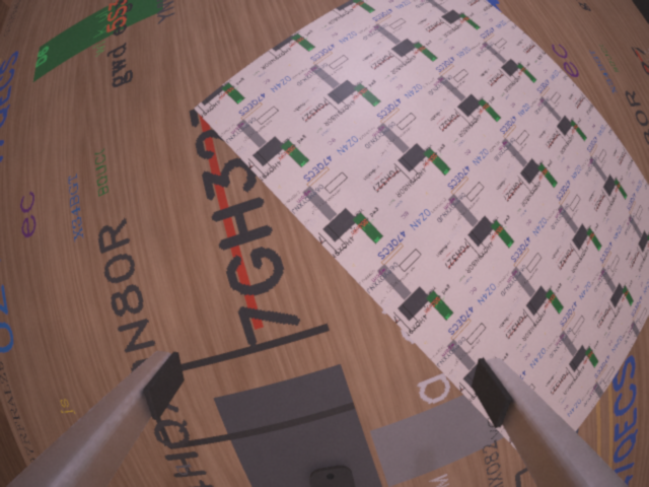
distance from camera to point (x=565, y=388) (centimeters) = 14.7
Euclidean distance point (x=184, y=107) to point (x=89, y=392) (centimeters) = 17.1
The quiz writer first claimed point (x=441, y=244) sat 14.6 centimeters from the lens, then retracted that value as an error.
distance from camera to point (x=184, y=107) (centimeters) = 16.3
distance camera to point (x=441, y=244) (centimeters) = 15.6
